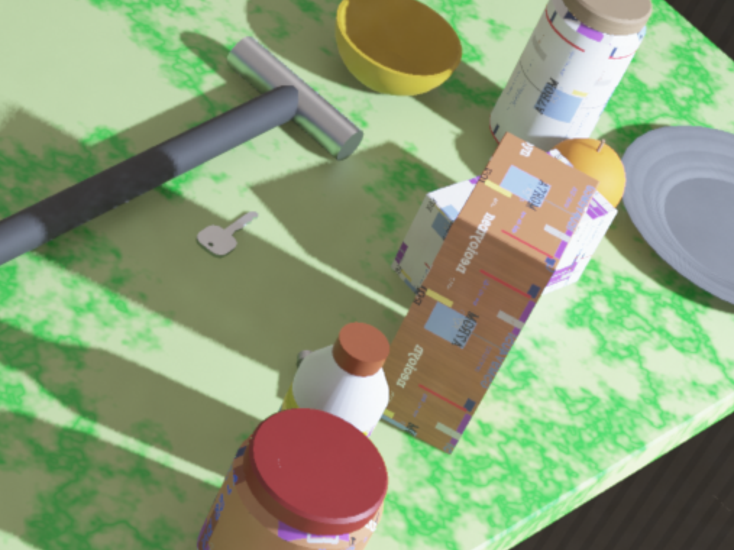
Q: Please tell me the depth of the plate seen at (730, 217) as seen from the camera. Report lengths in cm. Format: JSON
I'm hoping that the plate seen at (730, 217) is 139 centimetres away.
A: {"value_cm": 161.9}
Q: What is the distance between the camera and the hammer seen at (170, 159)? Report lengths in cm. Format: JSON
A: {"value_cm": 142.2}
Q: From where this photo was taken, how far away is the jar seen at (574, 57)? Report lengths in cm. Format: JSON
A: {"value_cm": 151.1}
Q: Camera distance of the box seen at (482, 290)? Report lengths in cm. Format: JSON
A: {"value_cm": 127}
